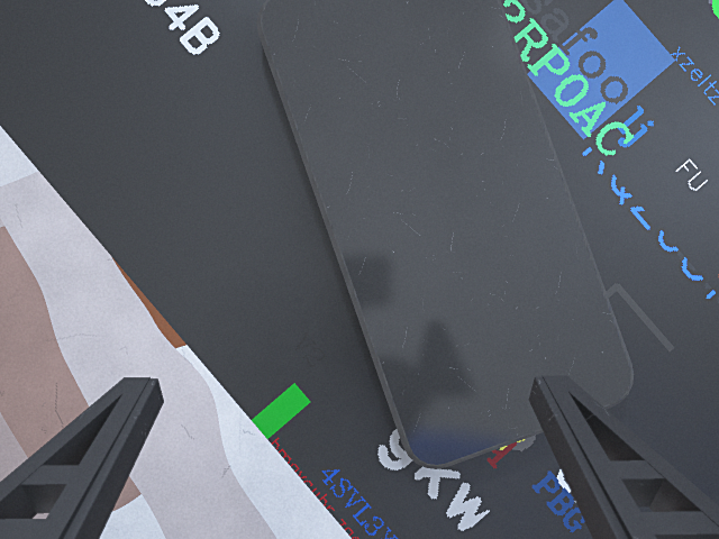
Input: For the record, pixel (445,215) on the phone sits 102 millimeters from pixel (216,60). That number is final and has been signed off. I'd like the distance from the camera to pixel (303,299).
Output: Approx. 168 millimeters
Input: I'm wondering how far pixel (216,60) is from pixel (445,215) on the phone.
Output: 102 millimeters
